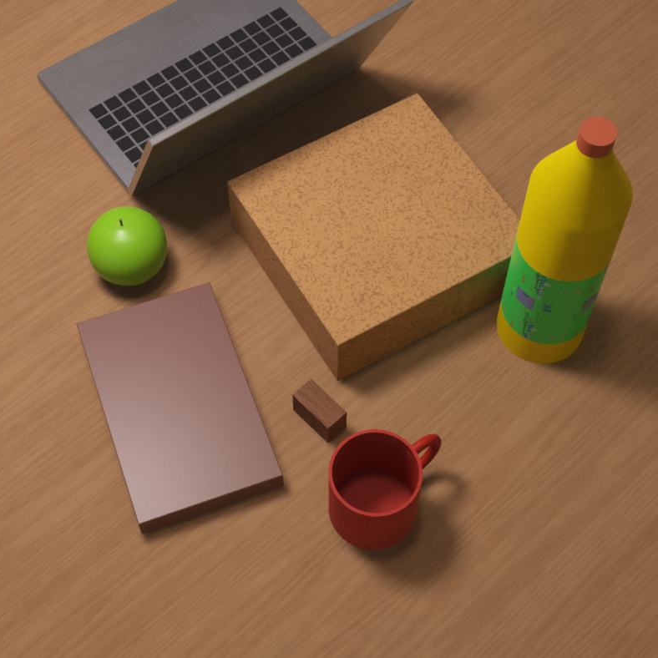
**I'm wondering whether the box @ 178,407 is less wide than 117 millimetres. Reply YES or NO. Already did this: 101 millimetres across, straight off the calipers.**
YES

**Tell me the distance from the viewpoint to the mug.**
839 millimetres

